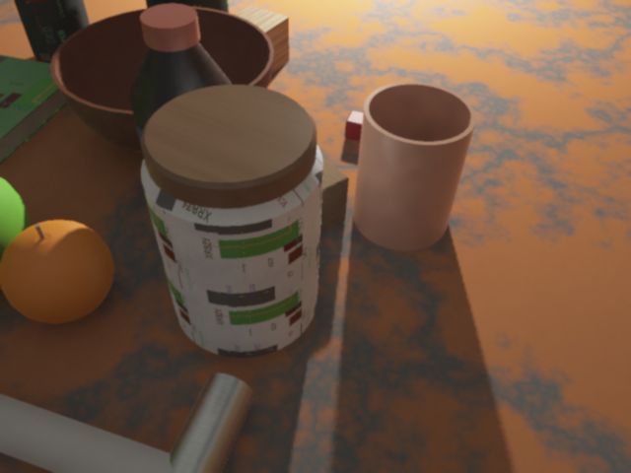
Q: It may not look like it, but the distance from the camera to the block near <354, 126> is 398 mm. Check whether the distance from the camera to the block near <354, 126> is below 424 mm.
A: yes
